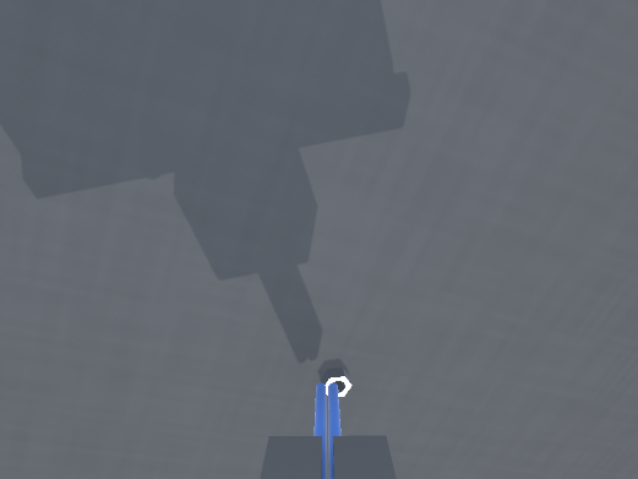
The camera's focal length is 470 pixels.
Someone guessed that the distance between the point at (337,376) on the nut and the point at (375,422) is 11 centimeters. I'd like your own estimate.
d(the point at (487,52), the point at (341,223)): 6.4 centimeters
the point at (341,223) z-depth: 14.8 centimeters
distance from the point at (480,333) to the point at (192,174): 12 centimeters
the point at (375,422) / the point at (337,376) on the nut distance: 3.6 centimeters
